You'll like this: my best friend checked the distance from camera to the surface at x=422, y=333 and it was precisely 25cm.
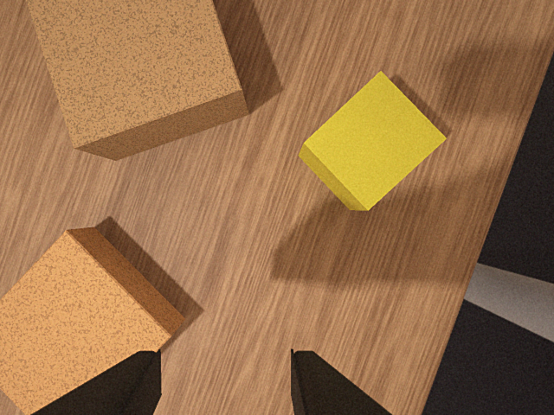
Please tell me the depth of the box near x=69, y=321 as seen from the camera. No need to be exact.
21cm
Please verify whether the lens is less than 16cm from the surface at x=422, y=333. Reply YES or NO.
NO
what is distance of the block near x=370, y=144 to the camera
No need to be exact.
20cm
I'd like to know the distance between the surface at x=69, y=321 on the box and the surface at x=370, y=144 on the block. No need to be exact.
18cm
